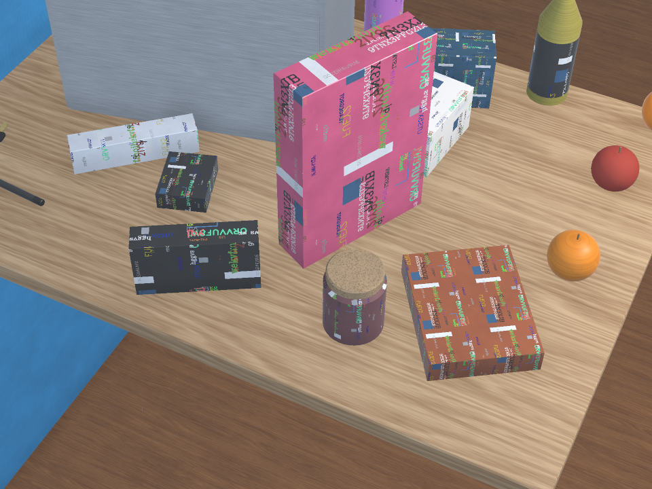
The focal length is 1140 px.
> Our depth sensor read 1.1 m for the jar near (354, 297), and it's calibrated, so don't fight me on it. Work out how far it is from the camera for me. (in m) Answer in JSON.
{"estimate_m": 1.1}
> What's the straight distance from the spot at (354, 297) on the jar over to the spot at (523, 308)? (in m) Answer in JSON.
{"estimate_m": 0.18}
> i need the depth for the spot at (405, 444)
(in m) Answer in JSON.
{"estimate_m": 1.1}
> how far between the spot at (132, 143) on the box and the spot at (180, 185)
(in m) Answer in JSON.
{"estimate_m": 0.09}
